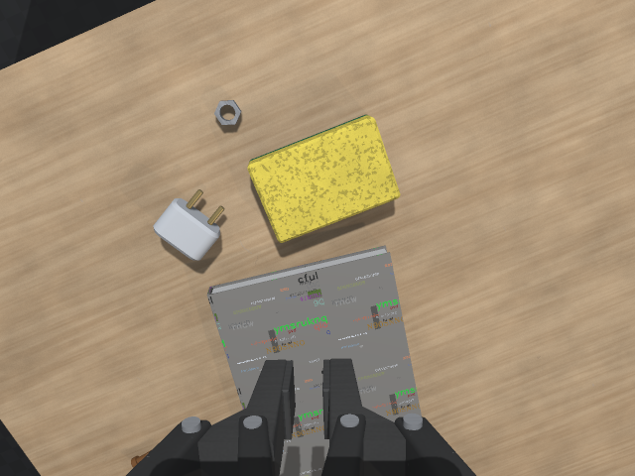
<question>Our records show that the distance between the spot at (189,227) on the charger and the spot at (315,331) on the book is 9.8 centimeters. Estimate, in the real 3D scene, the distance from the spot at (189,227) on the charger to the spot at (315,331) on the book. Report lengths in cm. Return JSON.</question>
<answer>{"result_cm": 9.8}</answer>
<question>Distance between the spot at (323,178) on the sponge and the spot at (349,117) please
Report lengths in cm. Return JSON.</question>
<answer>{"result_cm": 4}</answer>
